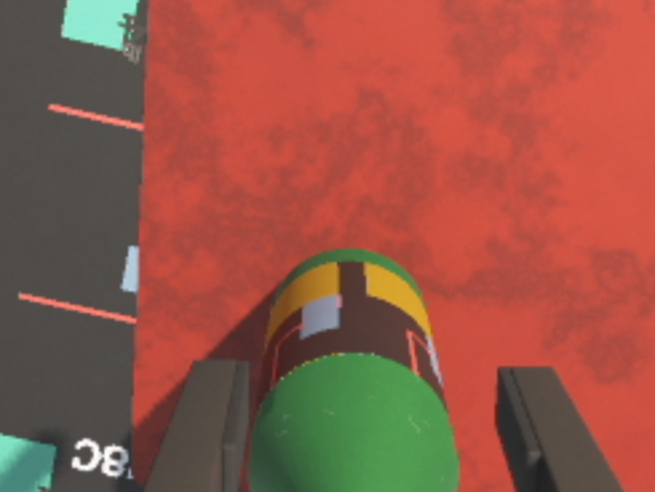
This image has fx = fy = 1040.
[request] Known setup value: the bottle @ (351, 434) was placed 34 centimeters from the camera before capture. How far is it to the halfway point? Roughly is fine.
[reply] It works out to 17 centimeters.
